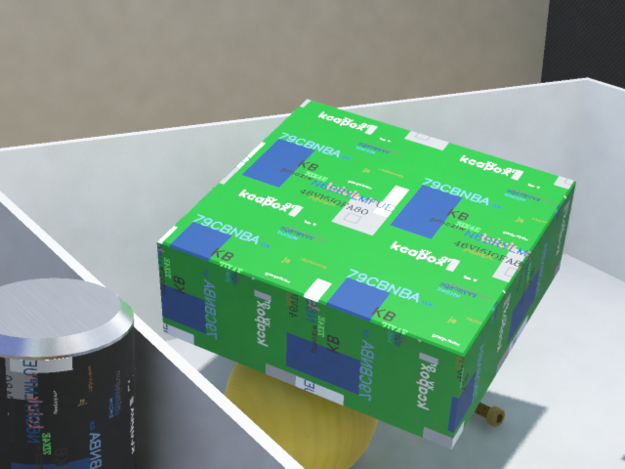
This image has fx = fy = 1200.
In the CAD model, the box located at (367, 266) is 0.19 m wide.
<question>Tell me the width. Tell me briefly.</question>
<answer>0.19 m wide.</answer>
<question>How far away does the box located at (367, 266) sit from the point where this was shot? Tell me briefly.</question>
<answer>The depth is 0.61 m.</answer>
